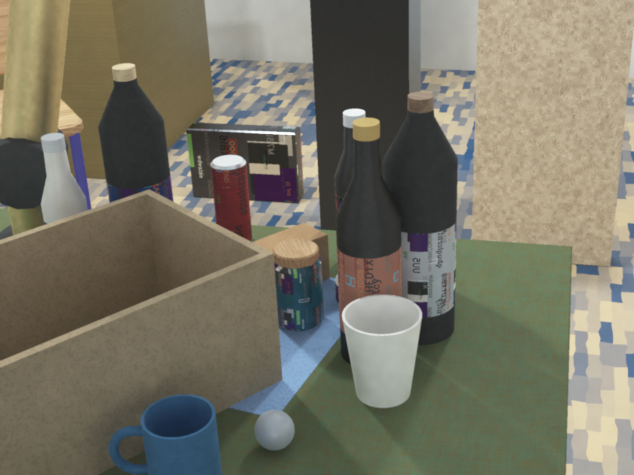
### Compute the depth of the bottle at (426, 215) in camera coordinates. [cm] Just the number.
115.5

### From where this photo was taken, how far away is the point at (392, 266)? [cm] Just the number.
114.2

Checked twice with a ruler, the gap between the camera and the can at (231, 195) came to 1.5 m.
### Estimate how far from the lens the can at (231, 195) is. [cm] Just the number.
150

